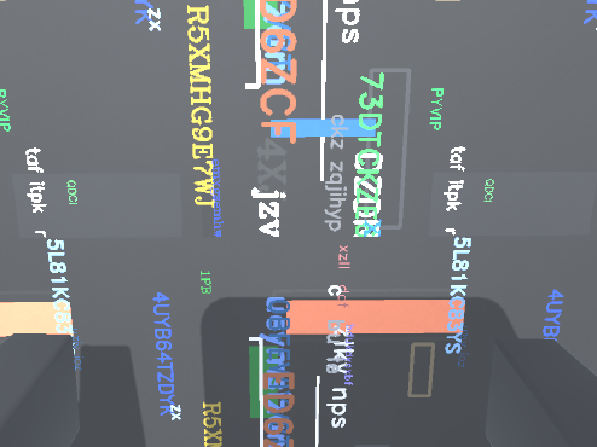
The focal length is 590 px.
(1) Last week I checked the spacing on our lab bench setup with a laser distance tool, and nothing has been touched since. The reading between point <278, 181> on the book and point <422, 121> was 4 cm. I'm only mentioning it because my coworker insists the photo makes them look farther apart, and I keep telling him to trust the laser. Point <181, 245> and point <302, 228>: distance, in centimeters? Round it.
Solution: 3 cm
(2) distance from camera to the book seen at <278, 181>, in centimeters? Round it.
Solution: 15 cm
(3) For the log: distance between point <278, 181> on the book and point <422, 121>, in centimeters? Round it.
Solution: 4 cm
